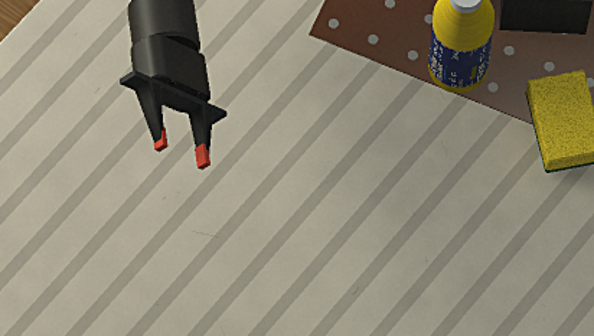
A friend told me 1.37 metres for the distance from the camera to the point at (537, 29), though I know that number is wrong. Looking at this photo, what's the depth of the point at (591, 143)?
2.69 metres.
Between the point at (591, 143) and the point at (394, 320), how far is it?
0.25 metres.
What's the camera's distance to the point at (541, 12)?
2.72 metres.
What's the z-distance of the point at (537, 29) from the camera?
2.76 metres.
